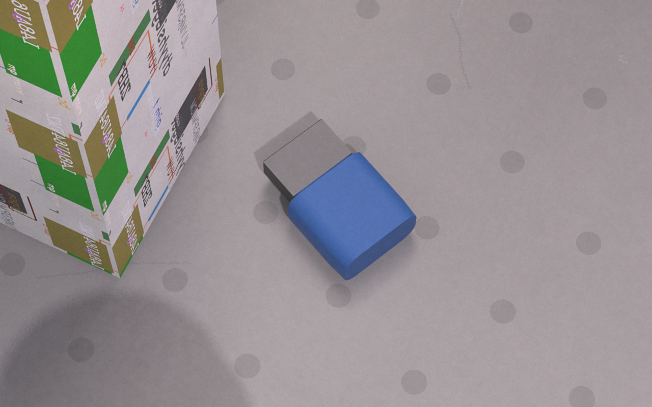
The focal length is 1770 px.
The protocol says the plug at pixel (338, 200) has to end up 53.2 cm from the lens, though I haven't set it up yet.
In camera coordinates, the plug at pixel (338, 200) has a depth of 49.1 cm.
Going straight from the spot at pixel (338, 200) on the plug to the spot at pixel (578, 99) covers 8.3 cm.
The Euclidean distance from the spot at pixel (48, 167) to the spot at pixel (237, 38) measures 10.5 cm.
